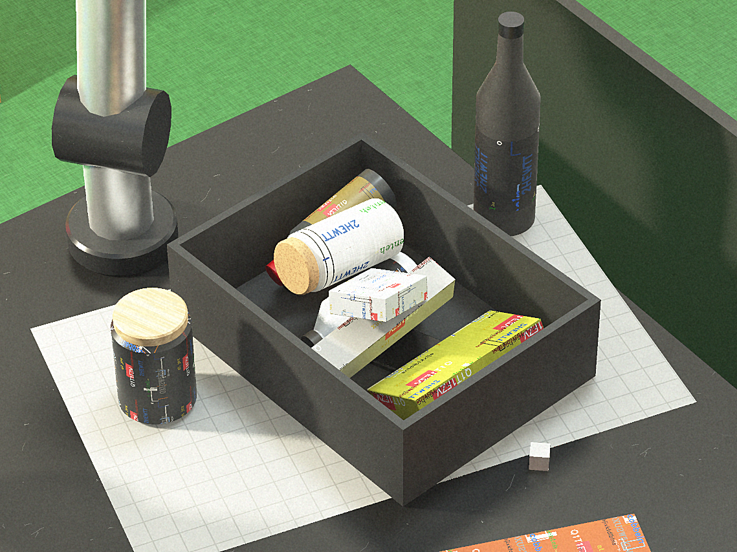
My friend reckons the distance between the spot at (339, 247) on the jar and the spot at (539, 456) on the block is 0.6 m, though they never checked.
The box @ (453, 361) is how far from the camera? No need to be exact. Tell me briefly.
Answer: 2.9 m or so.
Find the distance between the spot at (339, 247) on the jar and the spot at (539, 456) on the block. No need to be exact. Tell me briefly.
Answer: Approximately 0.3 m.
